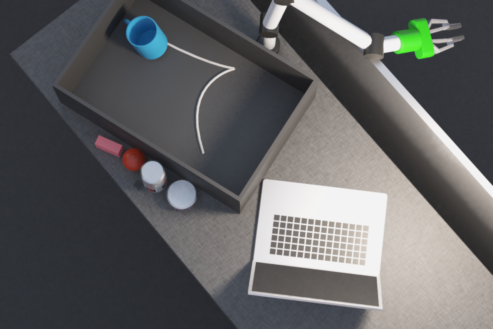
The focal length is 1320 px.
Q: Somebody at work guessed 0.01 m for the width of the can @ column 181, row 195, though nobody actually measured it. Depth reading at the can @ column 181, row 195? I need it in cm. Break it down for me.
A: Actual size ≈ 8.5 cm
Edges: (166, 195), (197, 195)
Size in the image = 197 − 166 = 31 px
Depth = focal length × actual size ÷ size in the image = 1320 × 8.5 ÷ 31 = 361.9 cm
